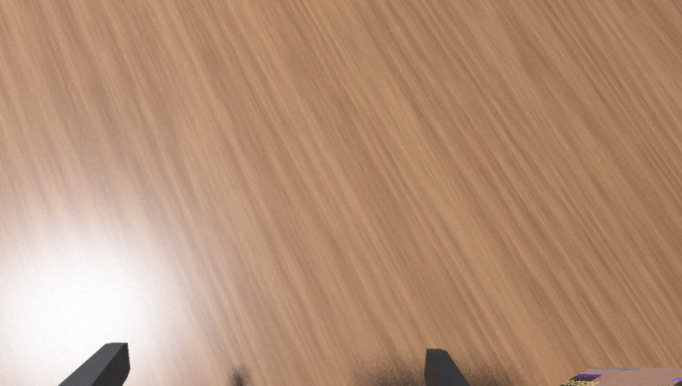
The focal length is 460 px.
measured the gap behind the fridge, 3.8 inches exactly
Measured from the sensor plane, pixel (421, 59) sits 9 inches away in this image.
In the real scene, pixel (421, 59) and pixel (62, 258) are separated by 7 inches, point to point.
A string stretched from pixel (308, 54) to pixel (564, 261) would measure 5.9 inches.
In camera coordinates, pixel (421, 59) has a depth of 9 inches.
